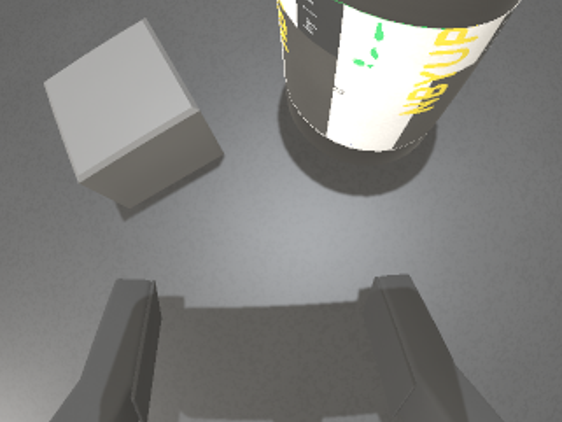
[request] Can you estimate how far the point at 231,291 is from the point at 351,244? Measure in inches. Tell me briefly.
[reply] It comes to 1.6 inches.
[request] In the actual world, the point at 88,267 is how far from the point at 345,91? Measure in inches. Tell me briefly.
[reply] It's about 4.1 inches.
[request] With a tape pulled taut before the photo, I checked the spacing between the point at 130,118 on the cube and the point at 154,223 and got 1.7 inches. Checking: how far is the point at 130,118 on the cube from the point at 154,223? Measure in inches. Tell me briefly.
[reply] Straight line: 1.7 inches.
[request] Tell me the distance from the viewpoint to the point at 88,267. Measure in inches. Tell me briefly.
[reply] 5 inches from the camera.
